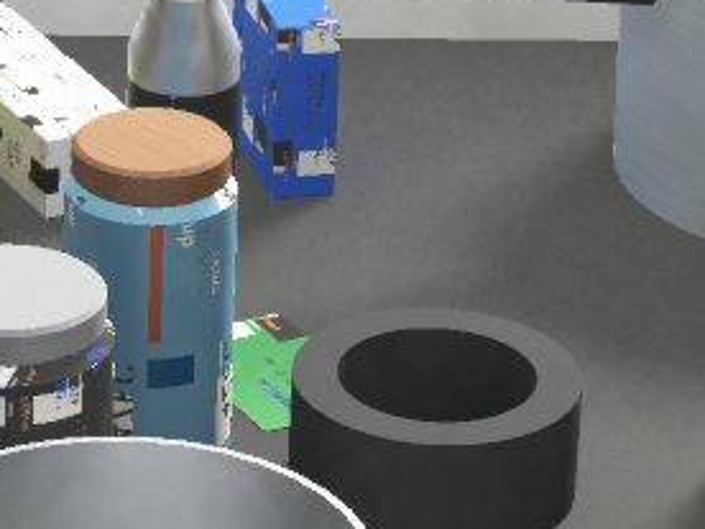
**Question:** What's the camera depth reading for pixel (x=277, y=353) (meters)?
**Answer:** Around 1.8 m.

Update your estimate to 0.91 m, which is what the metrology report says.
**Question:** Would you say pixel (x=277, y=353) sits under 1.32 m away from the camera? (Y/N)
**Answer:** Y.

